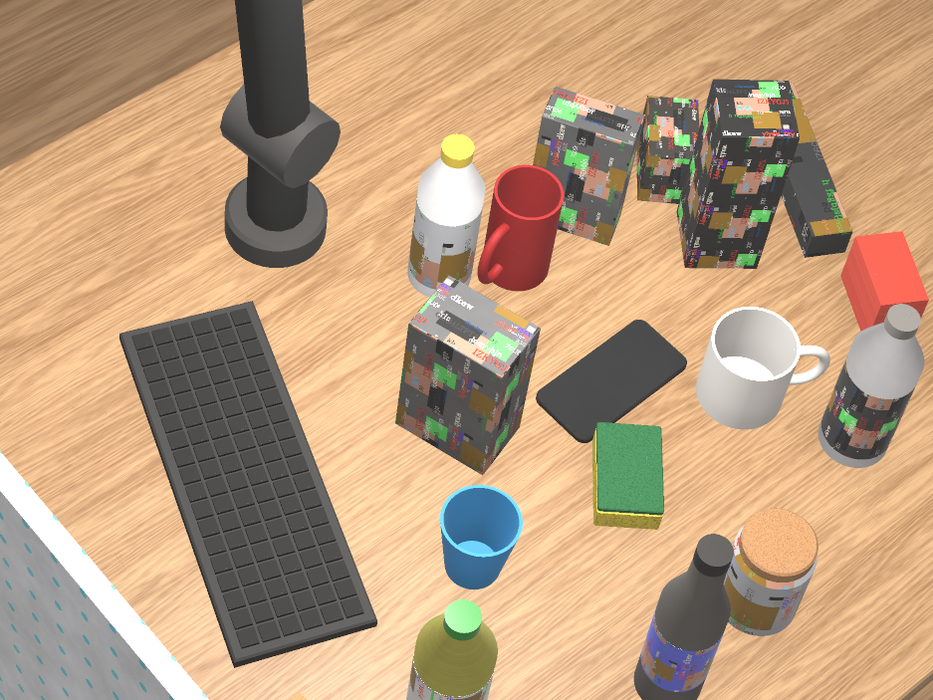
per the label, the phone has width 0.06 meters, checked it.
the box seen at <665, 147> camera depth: 2.02 meters
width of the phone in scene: 0.06 meters
